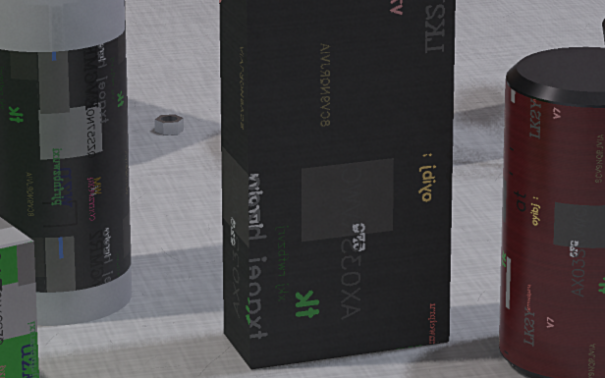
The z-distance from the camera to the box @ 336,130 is 97 centimeters.
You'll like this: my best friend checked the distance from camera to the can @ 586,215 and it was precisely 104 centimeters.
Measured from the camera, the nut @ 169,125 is 138 centimeters away.
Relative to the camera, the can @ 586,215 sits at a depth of 104 centimeters.
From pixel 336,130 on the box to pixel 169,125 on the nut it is 33 centimeters.
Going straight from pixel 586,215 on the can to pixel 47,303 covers 25 centimeters.
